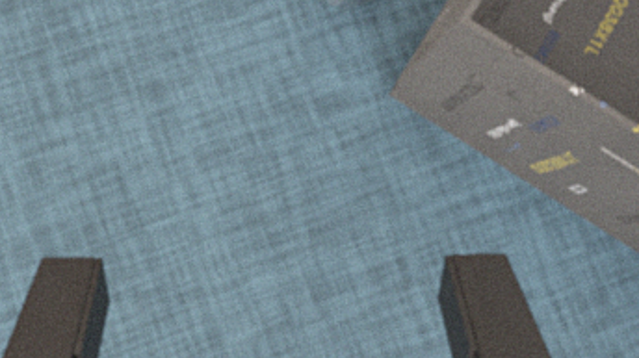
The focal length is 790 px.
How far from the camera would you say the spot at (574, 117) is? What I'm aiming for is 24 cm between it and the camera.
21.7 cm
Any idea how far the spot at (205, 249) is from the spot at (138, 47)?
7.6 cm
